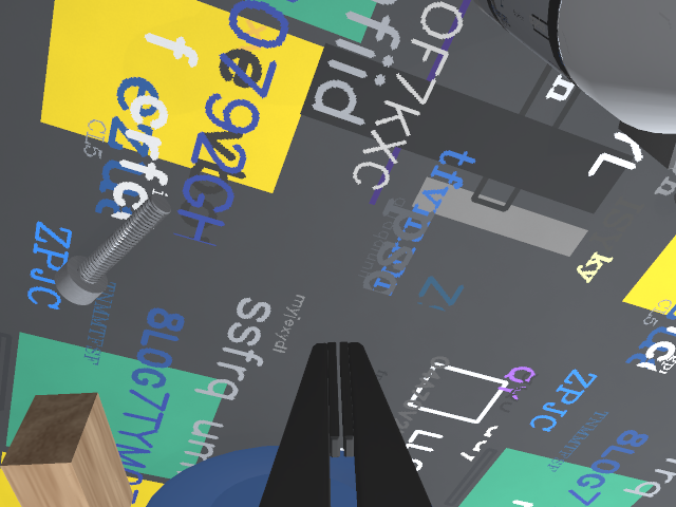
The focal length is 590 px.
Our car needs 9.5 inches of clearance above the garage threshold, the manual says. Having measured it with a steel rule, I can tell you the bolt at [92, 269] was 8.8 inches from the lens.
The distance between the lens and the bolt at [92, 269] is 8.8 inches.
